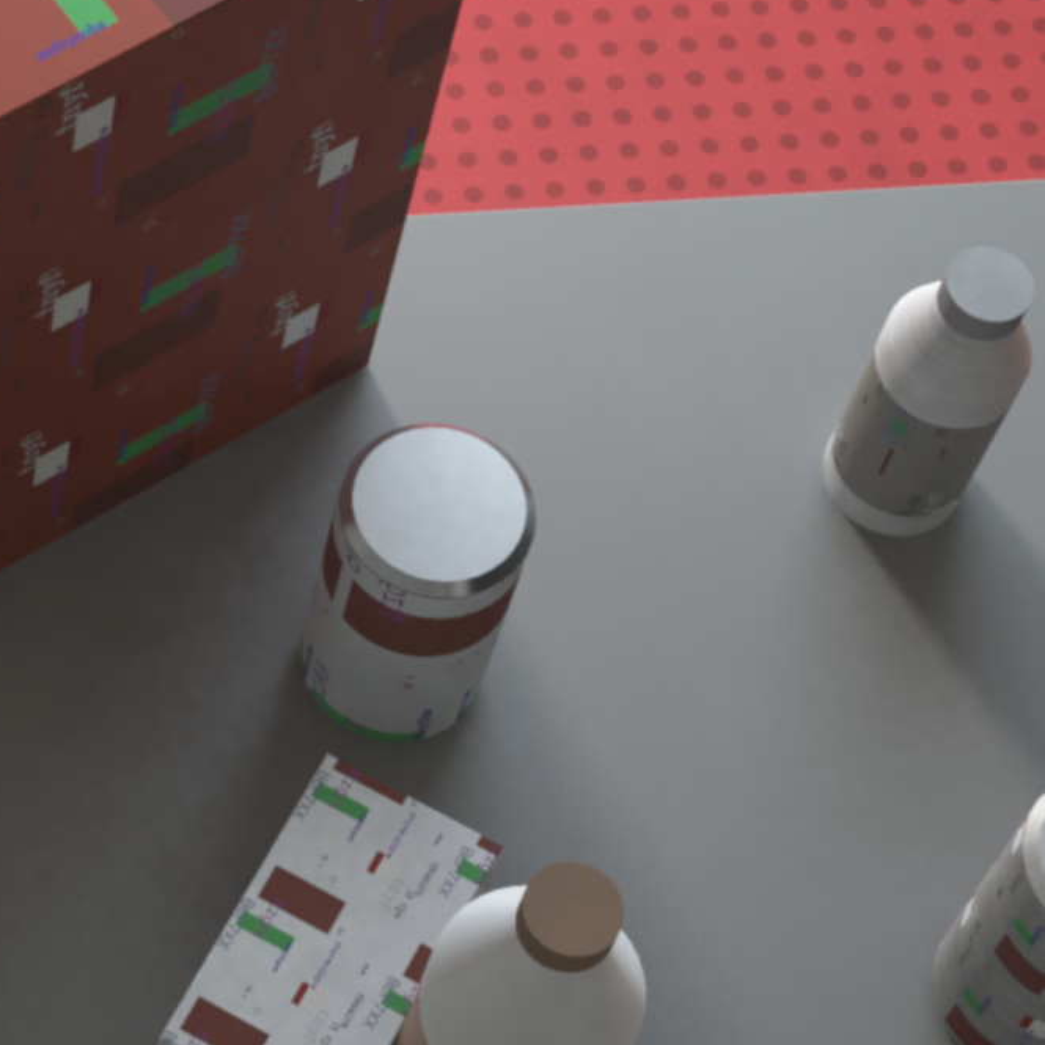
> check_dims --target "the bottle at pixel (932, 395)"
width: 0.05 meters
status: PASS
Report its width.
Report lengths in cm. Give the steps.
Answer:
Real span ~ 5.0 cm (from the question)
There's nothing to calculate: the width is 5.0 cm.
